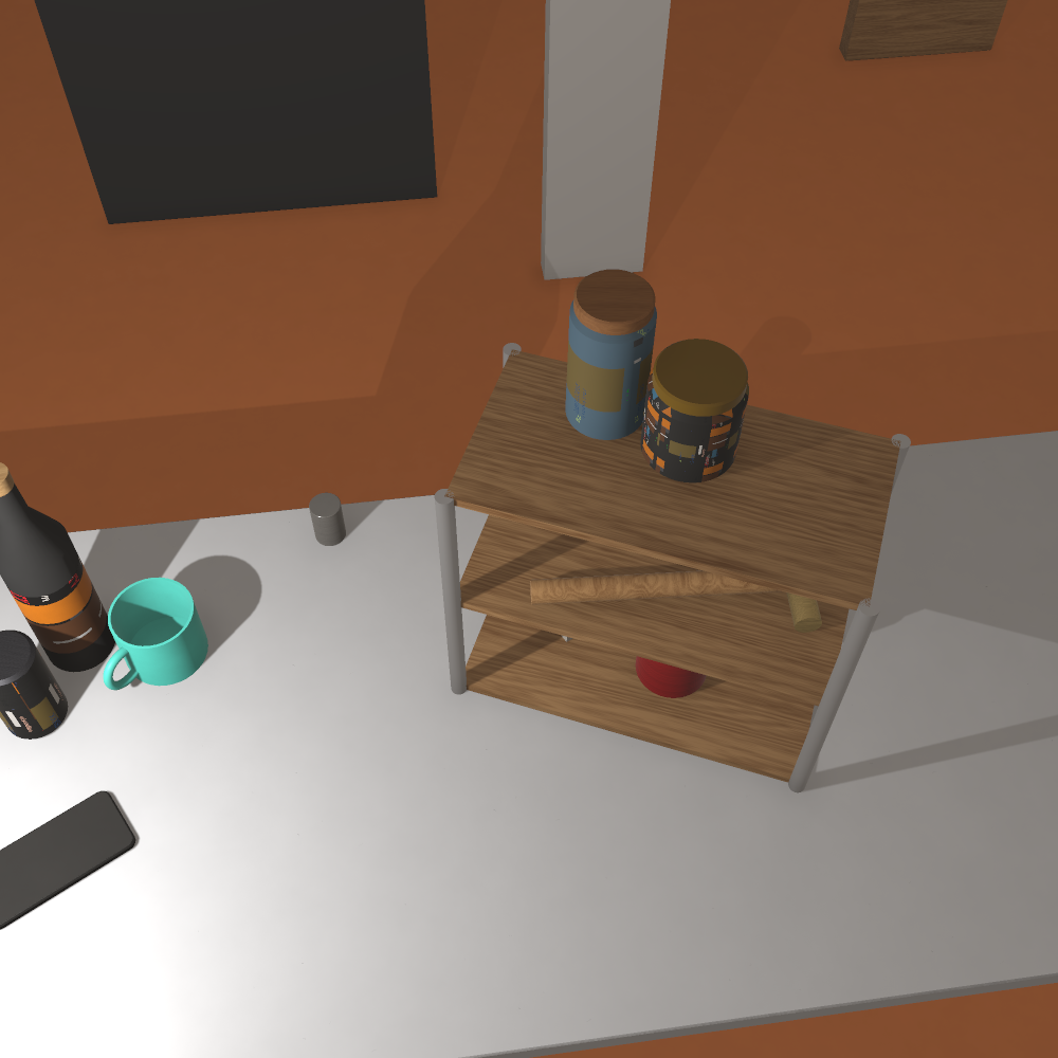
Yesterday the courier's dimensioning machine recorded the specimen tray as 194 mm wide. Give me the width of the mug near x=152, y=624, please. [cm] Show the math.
Depth ~ 137.0 cm
Edges: (112, 635), (202, 627)
Apparent size = sqrt((202 - 112)**2 + (635 - 627)**2) = 90 px
Focal length ~ 1260 px
Real size = depth * apparent size / focal length = 137.0 * 90 / 1260 = 9.8 cm
